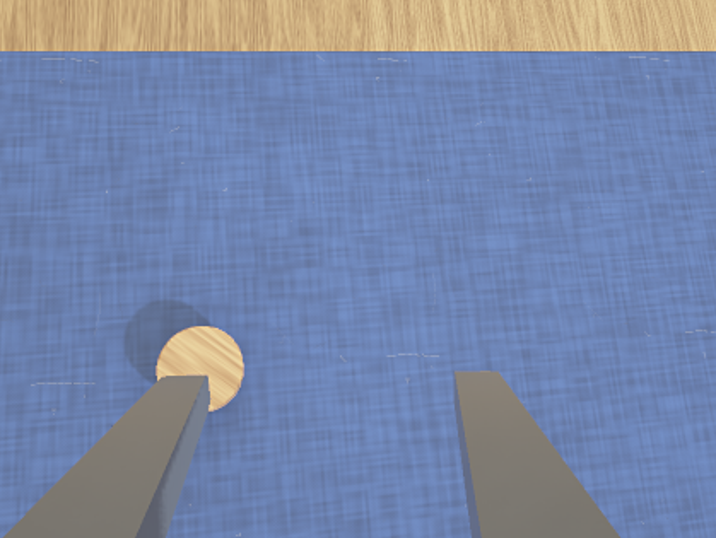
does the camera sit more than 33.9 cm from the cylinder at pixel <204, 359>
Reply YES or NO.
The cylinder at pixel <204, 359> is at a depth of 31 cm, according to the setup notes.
NO
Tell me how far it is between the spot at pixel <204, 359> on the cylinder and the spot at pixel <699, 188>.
Straight line: 26 cm.
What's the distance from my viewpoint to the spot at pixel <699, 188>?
38 cm.
